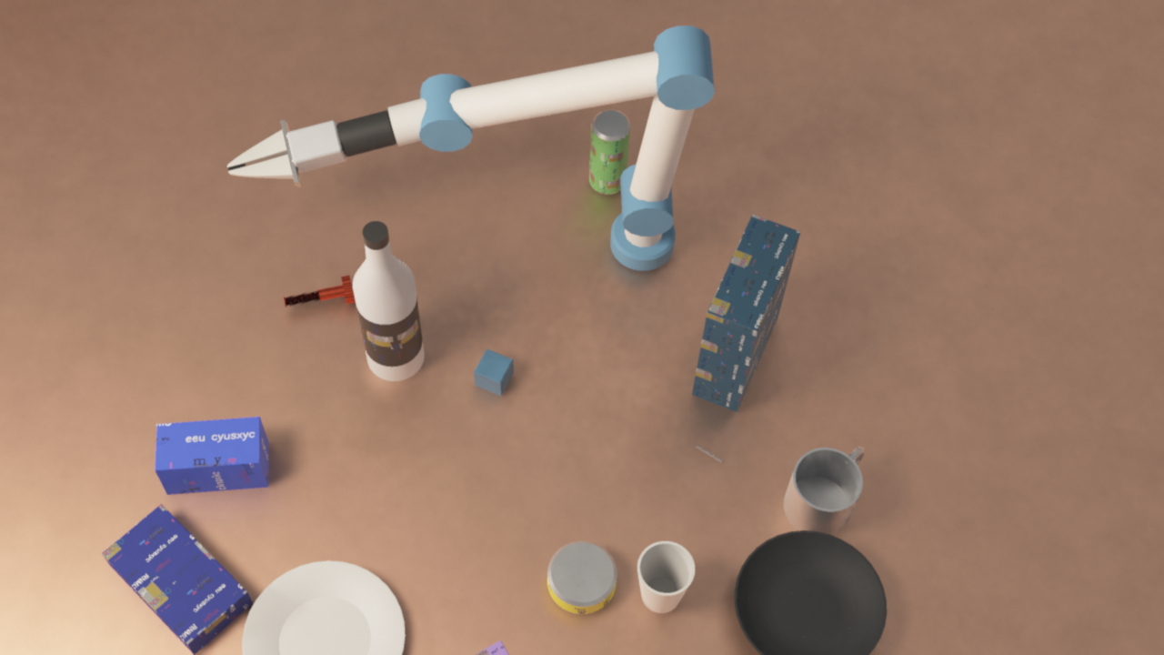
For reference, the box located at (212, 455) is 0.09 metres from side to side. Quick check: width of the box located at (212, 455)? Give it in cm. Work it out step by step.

Physical span = 9.0 cm, as given
So the width is 9.0 cm.
